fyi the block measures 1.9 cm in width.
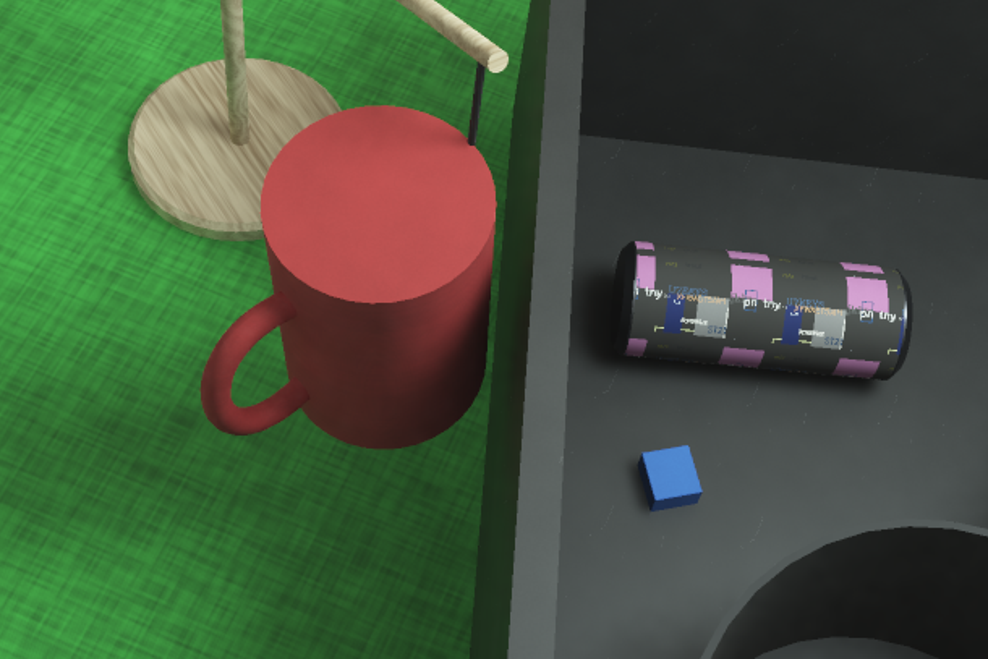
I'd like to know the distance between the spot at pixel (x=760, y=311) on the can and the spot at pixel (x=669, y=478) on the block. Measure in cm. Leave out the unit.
6.9
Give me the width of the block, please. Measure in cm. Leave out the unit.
1.9
